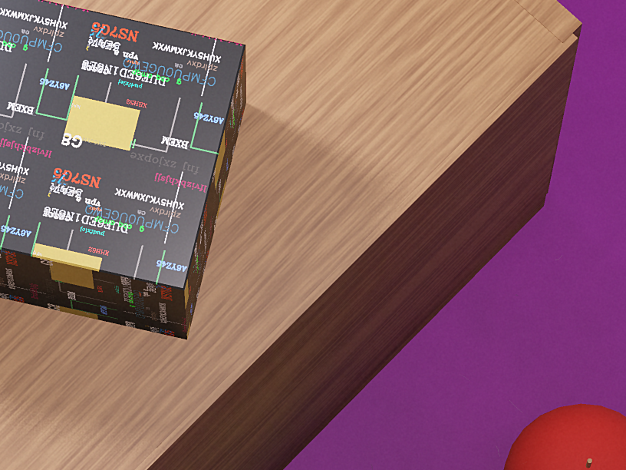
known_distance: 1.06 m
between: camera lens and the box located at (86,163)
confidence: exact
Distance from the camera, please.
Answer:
That's 1.06 m.
